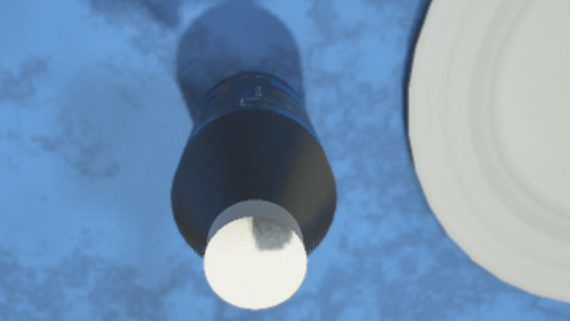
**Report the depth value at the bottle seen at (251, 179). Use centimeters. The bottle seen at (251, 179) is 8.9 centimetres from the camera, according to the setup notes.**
8.9 centimeters

